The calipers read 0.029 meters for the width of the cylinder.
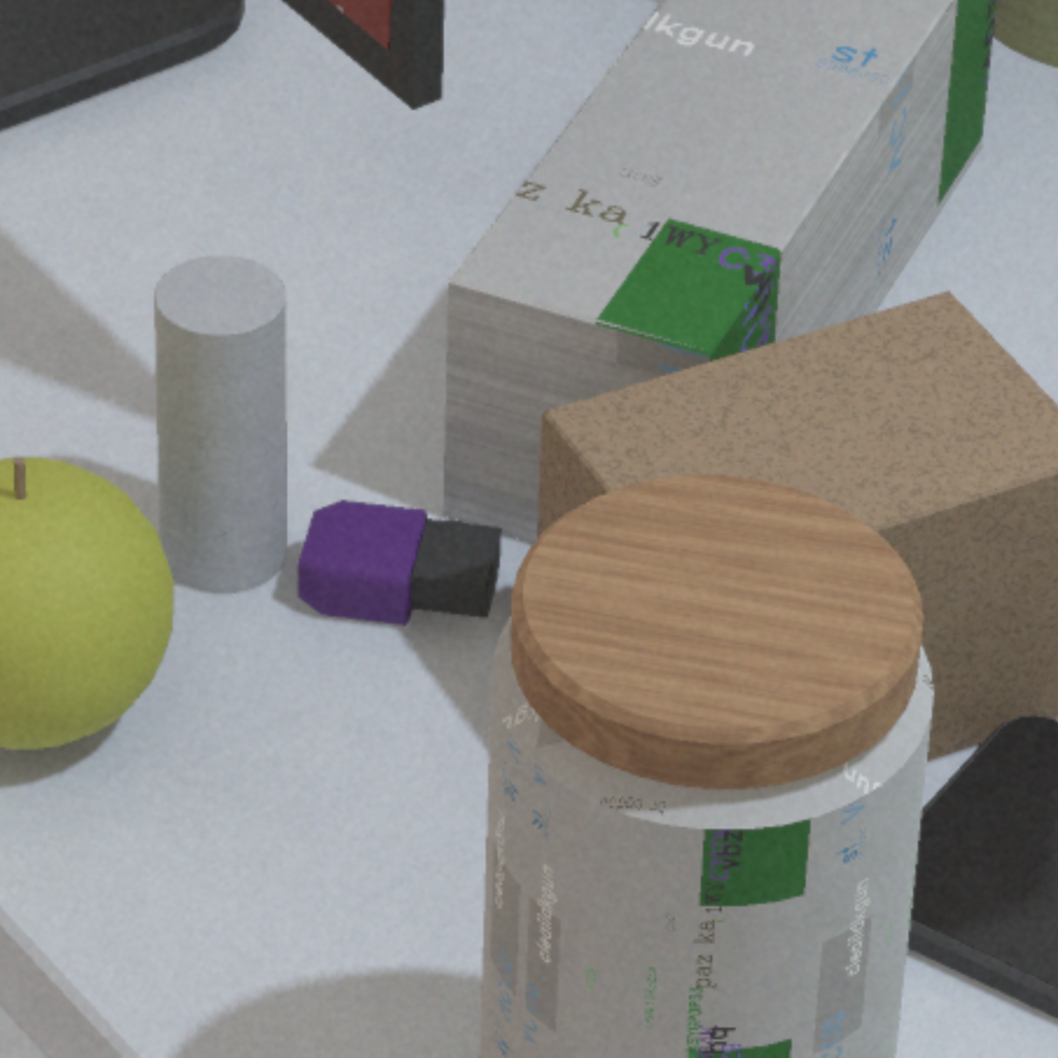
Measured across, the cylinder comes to 0.029 meters.
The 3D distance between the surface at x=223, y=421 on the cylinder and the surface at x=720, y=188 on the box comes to 0.132 meters.
